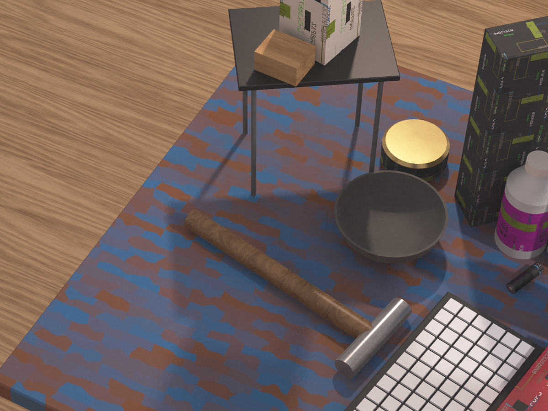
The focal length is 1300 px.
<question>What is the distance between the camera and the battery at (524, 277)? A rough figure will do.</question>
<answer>The depth is 151 centimetres.</answer>
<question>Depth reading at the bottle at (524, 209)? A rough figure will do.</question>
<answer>I'd estimate 148 centimetres.</answer>
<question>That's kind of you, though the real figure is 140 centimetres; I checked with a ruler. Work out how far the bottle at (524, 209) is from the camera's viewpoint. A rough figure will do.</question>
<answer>That's 140 centimetres.</answer>
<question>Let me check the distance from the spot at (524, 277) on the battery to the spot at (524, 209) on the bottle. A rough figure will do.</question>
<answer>Straight line: 8 centimetres.</answer>
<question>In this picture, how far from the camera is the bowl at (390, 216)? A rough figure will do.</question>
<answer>That's 149 centimetres.</answer>
